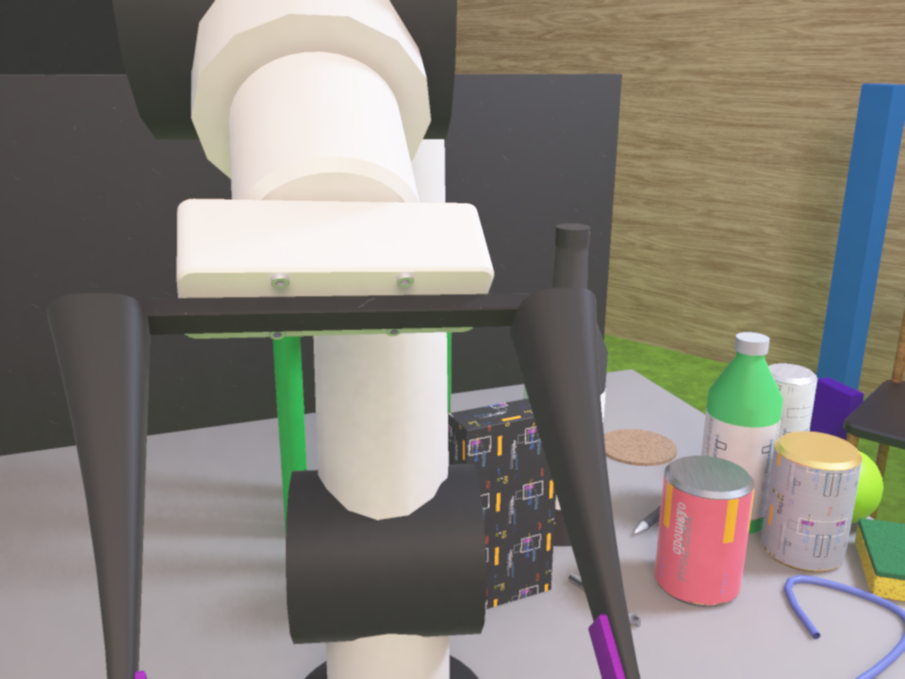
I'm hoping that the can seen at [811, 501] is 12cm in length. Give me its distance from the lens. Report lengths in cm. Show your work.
Actual size ≈ 12.6 cm
Endpoints: (798, 570), (821, 433)
Apparent size = √((821 - 798)² + (570 - 433)²) = 139 px
Focal length ≈ 850 px
Depth = focal length × actual size / apparent size = 850 × 12.6 / 139 = 77.1 cm
